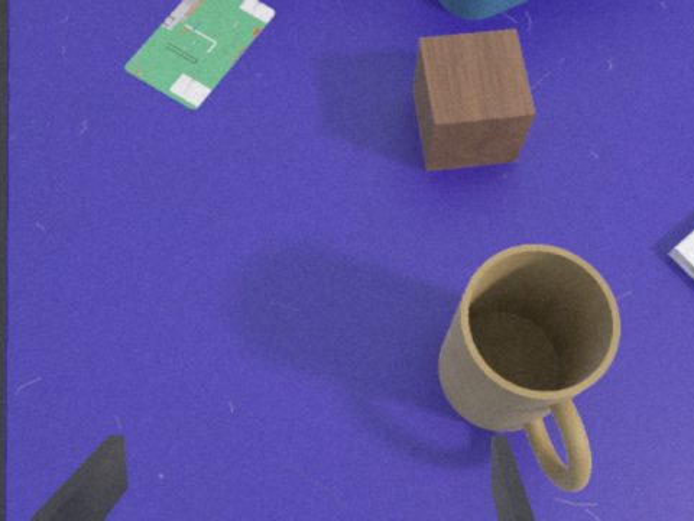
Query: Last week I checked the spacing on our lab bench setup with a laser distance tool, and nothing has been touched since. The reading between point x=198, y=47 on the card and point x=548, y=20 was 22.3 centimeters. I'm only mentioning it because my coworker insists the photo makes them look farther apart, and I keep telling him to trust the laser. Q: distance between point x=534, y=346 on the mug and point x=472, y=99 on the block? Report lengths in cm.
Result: 13.8
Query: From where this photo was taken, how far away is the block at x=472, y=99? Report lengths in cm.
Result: 41
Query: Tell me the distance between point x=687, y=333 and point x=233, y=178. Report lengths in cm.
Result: 27.3
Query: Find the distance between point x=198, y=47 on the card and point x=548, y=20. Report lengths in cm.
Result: 22.3
